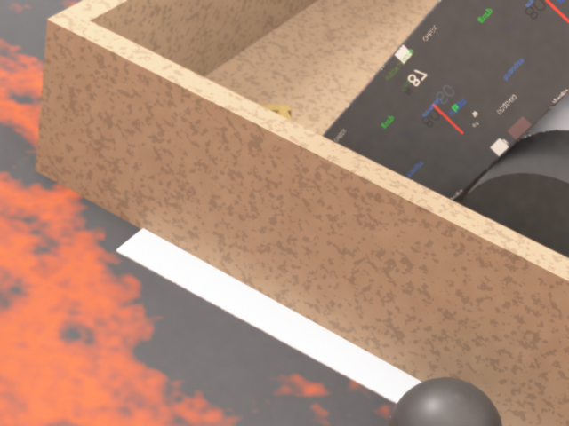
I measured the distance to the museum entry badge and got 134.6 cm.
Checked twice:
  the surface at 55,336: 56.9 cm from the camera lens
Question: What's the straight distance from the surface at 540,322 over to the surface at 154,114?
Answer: It comes to 20.8 cm.

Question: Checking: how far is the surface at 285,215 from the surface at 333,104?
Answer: 19.3 cm

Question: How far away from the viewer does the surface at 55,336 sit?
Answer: From what you told me, 56.9 cm.

